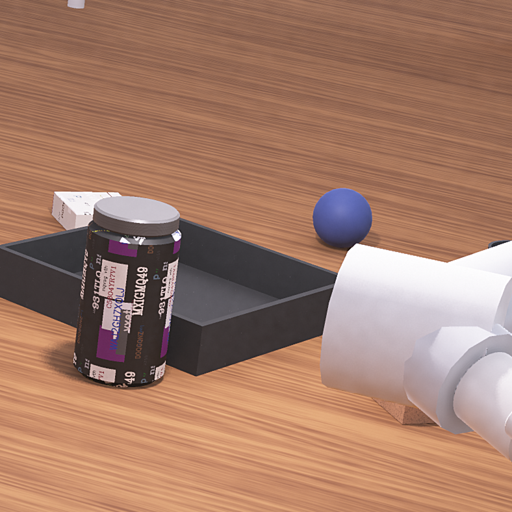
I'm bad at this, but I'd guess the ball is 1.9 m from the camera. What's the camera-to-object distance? 2.19 m.
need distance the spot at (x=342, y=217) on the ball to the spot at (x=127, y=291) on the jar 0.53 m.
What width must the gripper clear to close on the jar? 0.08 m.
